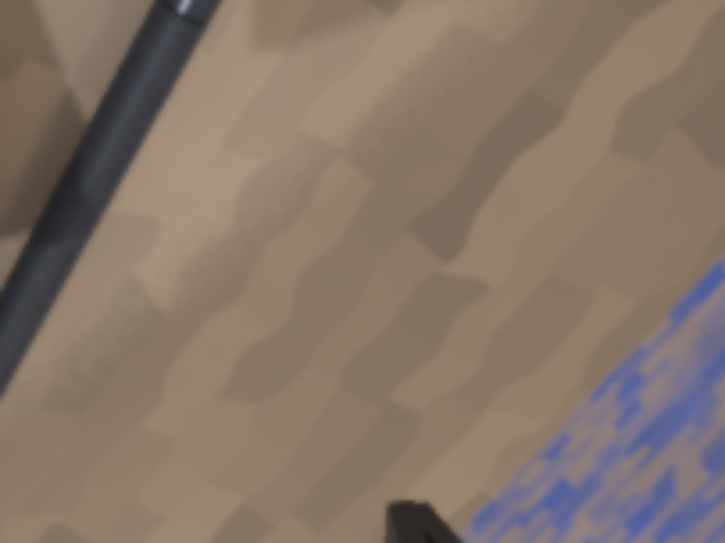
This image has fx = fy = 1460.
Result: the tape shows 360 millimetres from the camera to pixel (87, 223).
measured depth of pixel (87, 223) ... 360 millimetres
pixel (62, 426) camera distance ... 402 millimetres
